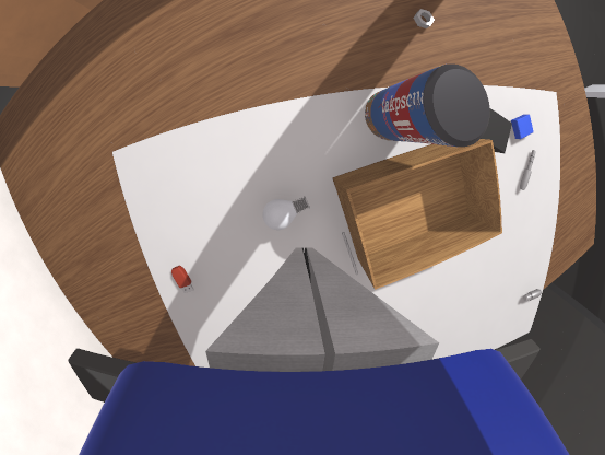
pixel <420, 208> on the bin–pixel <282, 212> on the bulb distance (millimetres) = 159
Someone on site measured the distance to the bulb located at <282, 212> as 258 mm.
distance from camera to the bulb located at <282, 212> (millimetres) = 258
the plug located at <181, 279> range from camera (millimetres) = 296
